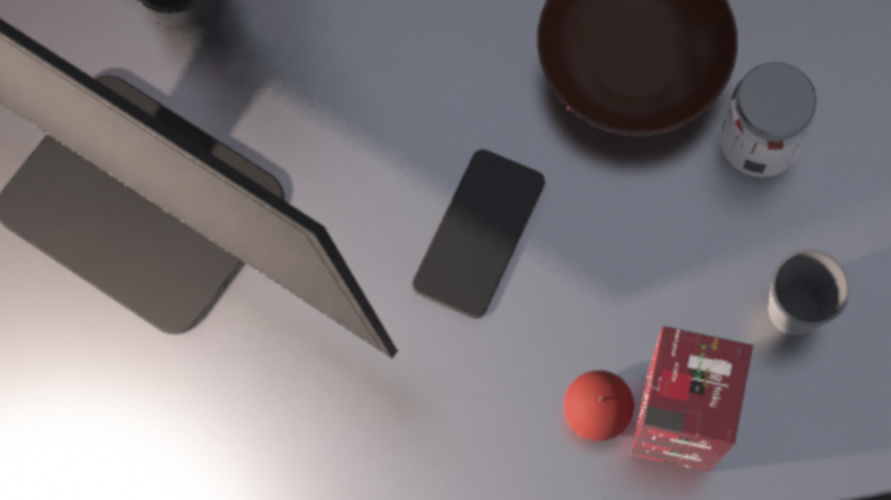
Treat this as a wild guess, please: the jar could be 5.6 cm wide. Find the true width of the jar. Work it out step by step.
Depth ≈ 118.6 cm
Opposite edges: (730, 100), (806, 138)
Apparent size = sqrt((806 - 730)^2 + (138 - 100)^2) = 85 px
Focal length ≈ 1400 px
True size = depth * apparent size / focal length = 118.6 * 85 / 1400 = 7.2 cm
